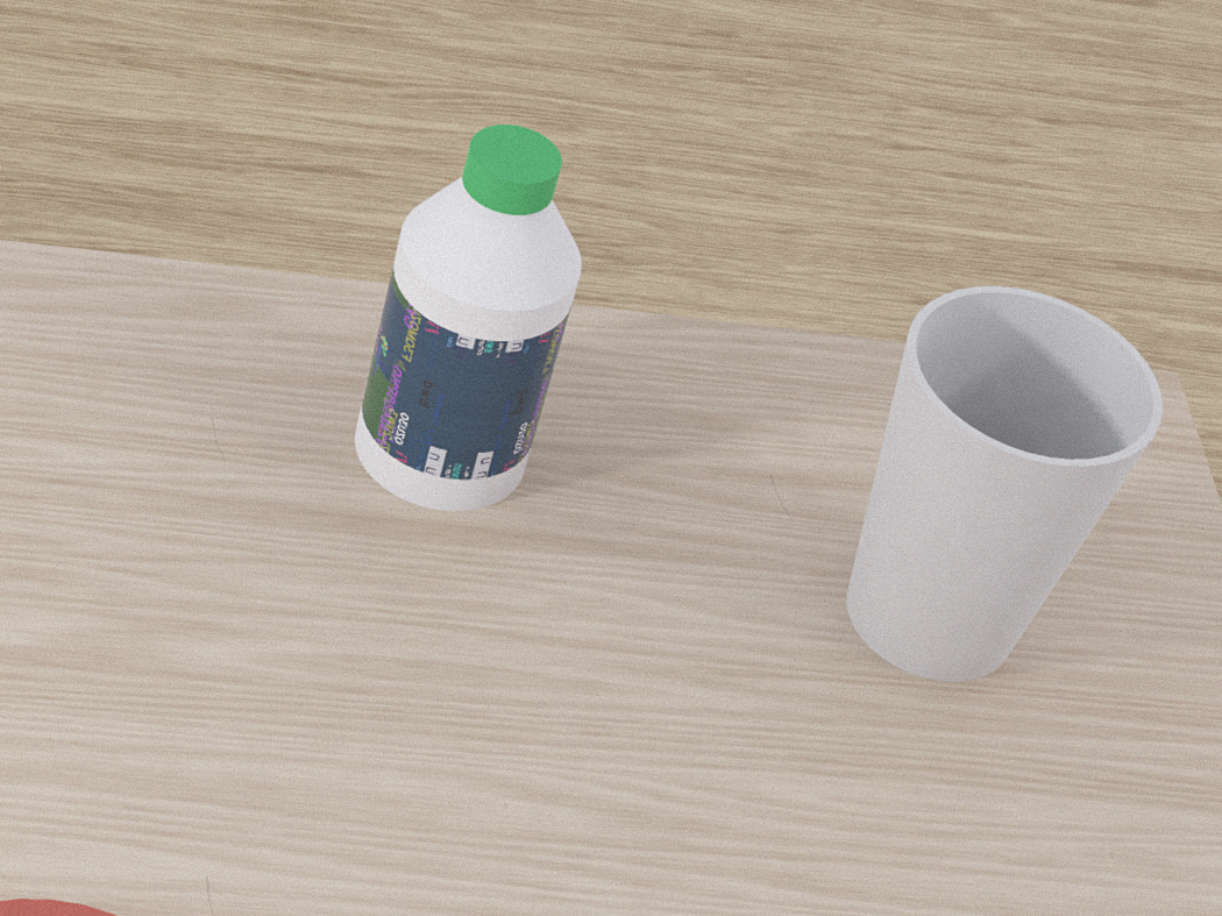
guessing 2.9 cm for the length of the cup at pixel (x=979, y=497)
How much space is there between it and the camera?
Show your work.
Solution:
Actual size ≈ 13.2 cm
Endpoints: (861, 638), (1079, 309)
Apparent size = √((1079 − 861)² + (638 − 309)²) = 395 px
Focal length ≈ 2980 px
Distance from the camera = focal length × actual size / apparent size = 2980 × 13.2 / 395 = 99.6 cm
